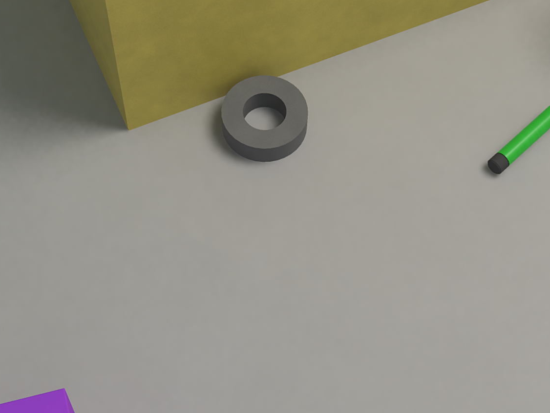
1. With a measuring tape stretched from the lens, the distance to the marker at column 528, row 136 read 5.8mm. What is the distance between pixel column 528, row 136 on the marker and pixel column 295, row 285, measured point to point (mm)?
~206mm.
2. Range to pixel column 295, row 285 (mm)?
~833mm.
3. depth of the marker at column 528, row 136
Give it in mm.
Roughly 878mm. The 5.8mm figure must have the wrong number or unit.
